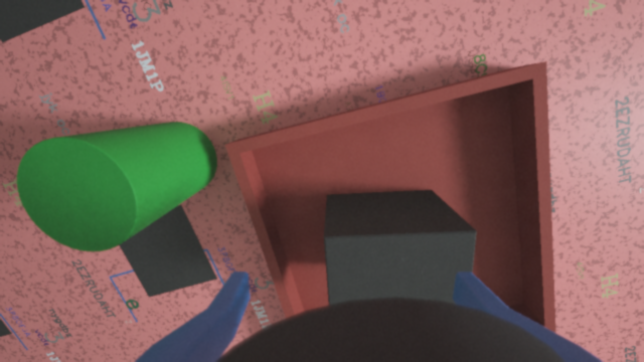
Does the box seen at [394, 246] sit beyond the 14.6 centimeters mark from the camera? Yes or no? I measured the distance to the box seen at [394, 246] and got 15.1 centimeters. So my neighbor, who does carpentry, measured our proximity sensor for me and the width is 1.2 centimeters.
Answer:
Yes
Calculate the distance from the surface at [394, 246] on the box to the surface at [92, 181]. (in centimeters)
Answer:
15.1 centimeters
